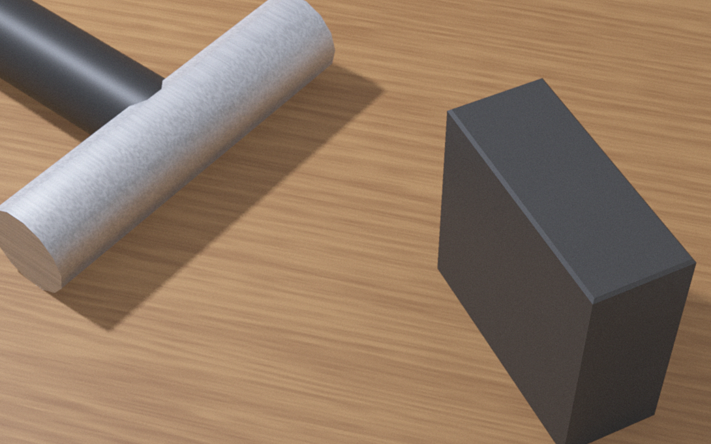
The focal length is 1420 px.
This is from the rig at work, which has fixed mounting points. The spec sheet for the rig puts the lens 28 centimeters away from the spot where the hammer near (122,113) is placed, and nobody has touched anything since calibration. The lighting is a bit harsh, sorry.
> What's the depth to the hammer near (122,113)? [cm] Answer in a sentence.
That's 28 centimeters.
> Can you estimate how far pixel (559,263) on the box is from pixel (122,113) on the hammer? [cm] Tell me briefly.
10 centimeters
